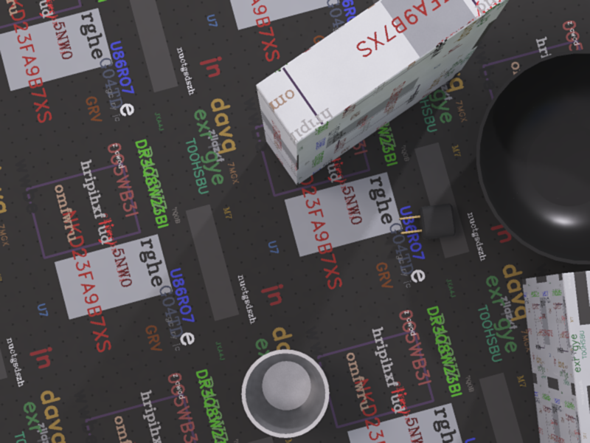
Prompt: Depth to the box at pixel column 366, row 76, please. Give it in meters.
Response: ~0.826 m.

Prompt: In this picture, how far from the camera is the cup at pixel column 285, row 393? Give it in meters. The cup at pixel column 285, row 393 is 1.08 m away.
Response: 1.08 m.

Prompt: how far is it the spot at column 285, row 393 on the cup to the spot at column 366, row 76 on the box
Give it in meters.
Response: ~0.363 m.

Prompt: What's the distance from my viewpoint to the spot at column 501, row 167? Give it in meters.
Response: ~1.082 m.

